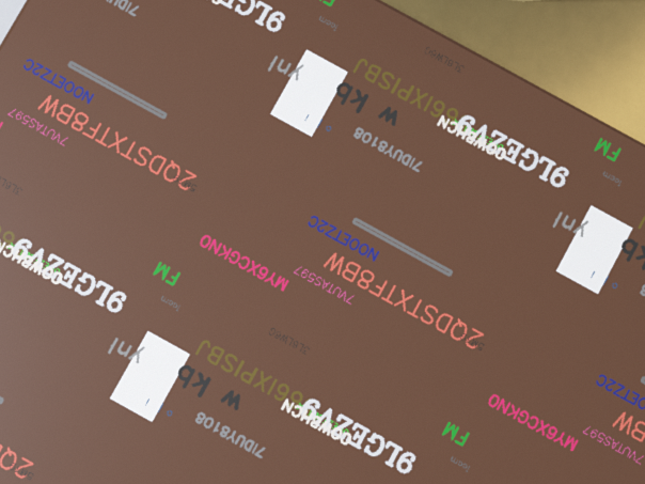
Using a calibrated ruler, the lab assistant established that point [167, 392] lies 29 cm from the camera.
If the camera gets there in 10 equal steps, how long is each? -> 2.9 cm.
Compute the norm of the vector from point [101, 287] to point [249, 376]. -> Approx. 3.7 cm.
